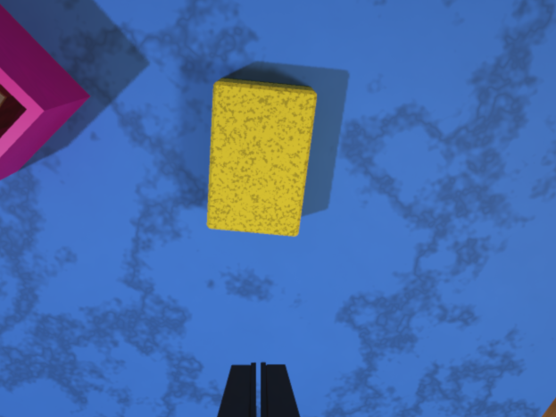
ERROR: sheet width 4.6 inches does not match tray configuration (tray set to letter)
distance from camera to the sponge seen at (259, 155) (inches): 11.4
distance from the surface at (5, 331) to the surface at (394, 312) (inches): 13.4
